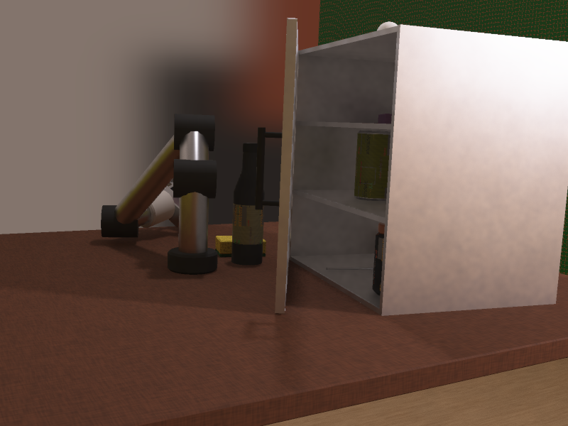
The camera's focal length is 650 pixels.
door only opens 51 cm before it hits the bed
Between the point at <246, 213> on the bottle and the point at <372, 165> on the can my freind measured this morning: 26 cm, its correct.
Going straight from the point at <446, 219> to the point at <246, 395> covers 45 cm.
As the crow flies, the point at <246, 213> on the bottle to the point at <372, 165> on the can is 26 cm.
